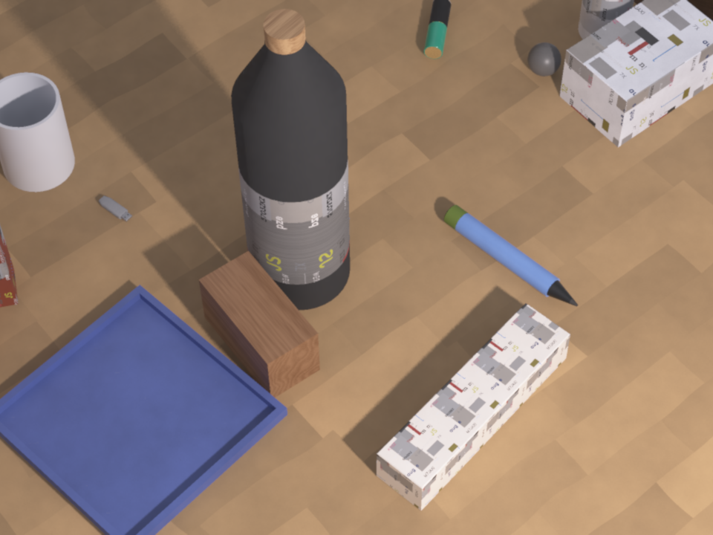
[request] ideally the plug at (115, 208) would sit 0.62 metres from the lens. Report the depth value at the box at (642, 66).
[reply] The depth is 1.49 metres.
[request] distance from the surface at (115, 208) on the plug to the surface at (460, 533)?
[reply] Somewhere around 0.44 metres.
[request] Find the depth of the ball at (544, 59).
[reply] It's 1.55 metres away.
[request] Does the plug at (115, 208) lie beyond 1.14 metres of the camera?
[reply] yes
